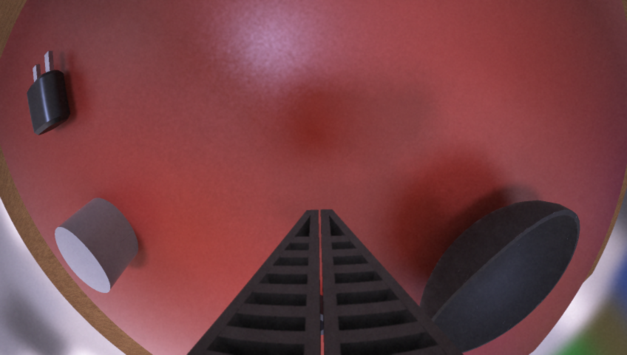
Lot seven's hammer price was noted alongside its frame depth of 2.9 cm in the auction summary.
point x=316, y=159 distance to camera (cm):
11
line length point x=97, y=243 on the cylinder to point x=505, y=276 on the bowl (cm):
29.1
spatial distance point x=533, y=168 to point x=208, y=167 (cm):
20.3
